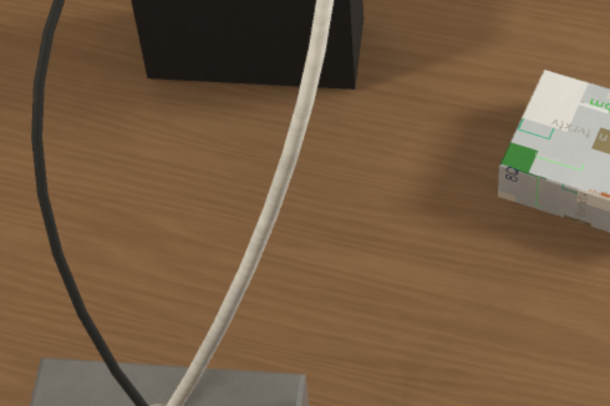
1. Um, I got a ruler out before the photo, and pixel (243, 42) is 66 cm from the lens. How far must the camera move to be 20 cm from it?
46 cm
